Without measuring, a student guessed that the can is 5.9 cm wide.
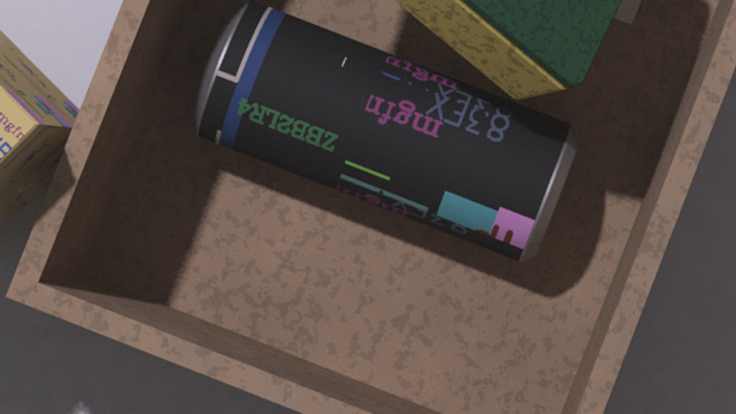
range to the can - 118.9 cm
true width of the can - 5.2 cm
